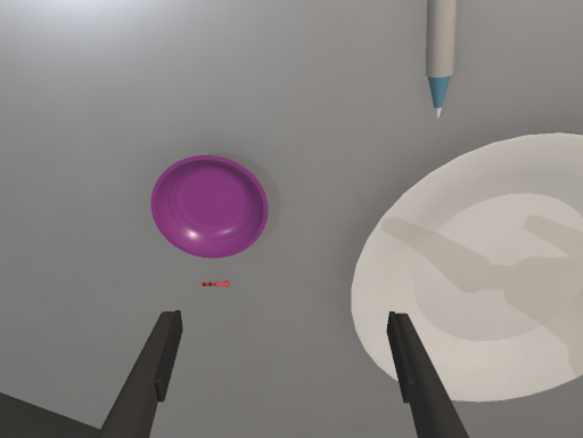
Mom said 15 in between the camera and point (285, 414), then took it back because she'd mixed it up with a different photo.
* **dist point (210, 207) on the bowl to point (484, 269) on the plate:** 8.4 in
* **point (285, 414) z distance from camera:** 18 in
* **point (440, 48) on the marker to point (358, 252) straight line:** 6.1 in
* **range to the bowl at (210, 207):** 13.6 in
